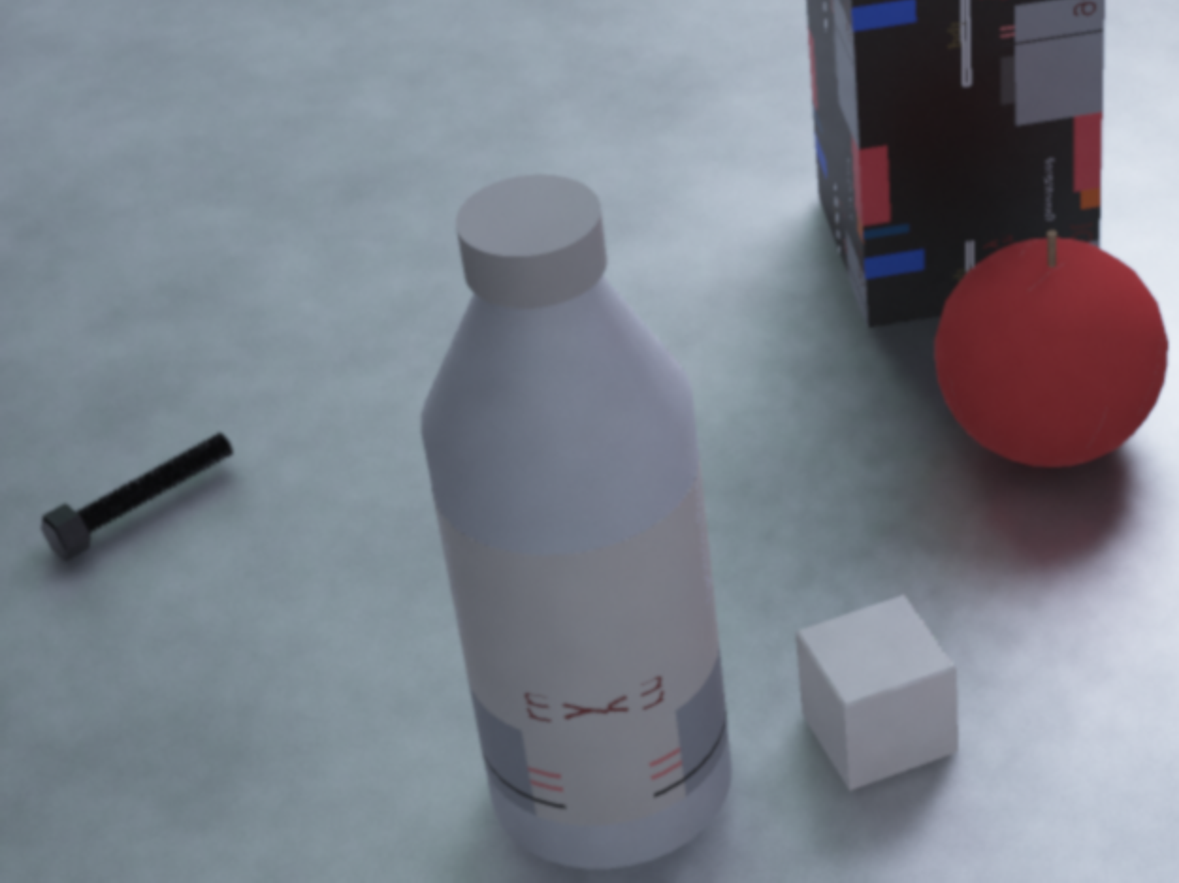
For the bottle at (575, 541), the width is 6 centimetres.
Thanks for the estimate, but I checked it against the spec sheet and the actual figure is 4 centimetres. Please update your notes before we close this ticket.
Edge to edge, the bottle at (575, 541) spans 4 centimetres.
